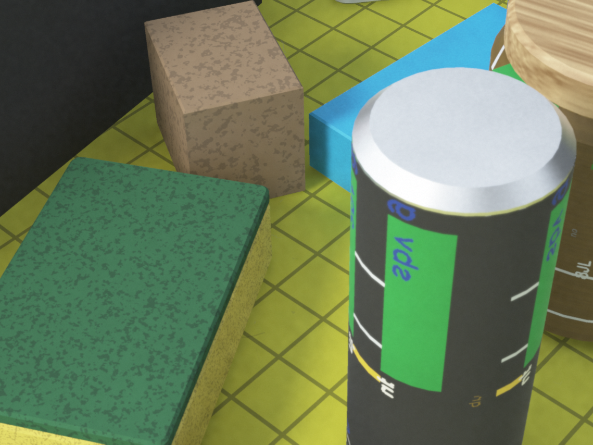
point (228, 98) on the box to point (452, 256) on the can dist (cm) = 17.1
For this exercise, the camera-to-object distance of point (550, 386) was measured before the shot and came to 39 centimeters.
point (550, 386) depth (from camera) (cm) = 39
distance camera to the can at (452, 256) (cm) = 27.1
